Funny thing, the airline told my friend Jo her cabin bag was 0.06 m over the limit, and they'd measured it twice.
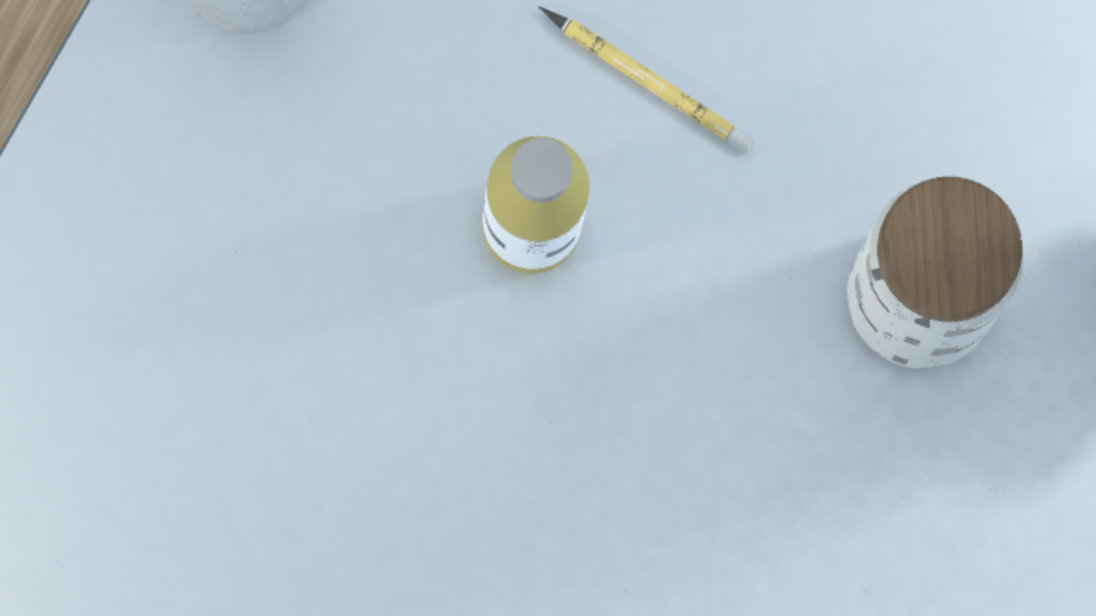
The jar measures 0.08 m across.
